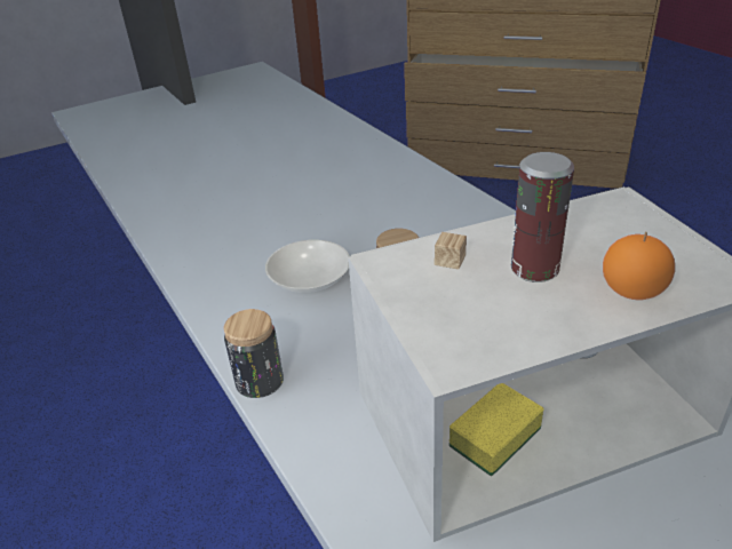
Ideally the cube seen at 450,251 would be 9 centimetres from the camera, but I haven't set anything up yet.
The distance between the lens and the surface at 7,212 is 265 centimetres.
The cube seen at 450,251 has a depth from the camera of 73 centimetres.
